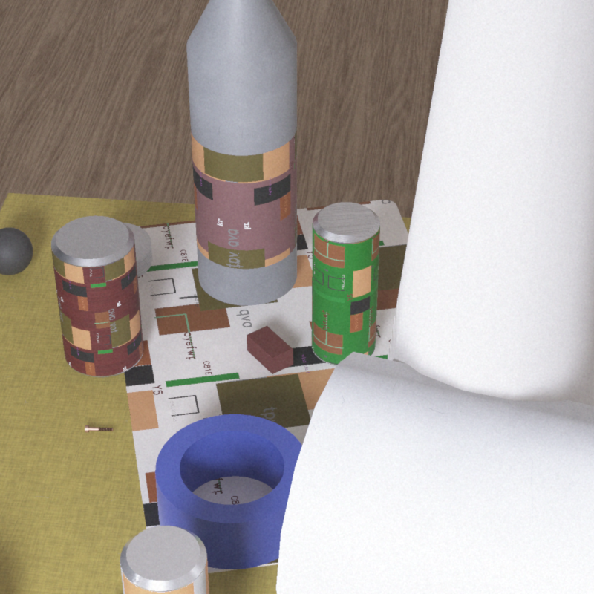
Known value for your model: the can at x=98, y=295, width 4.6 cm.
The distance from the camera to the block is 90.6 cm.
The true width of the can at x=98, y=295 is 4.6 cm.
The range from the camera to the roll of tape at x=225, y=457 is 83.3 cm.
